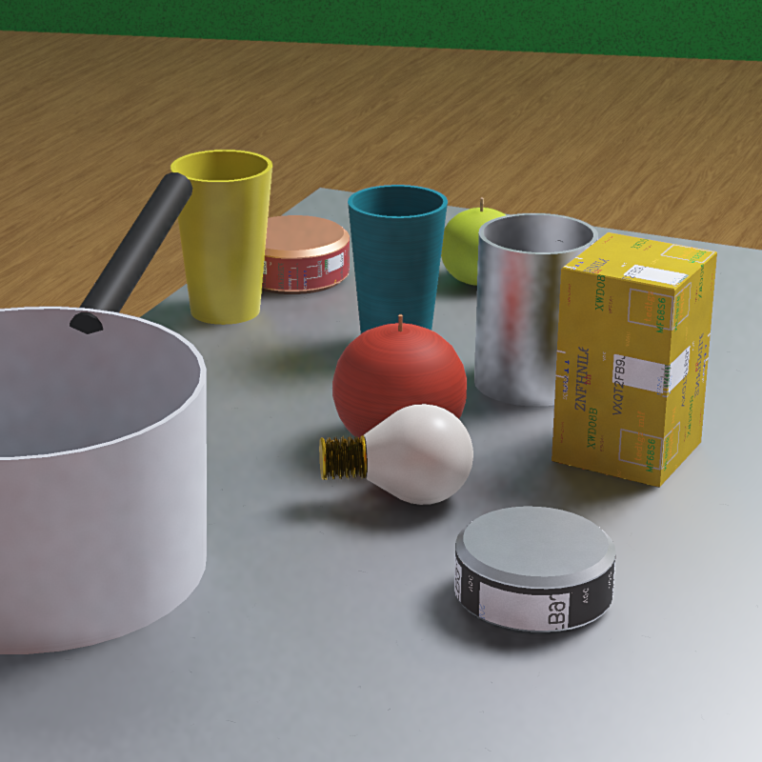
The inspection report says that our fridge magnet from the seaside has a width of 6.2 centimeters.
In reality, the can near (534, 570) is 8.3 centimeters wide.
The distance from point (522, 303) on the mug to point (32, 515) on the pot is 40.9 centimeters.
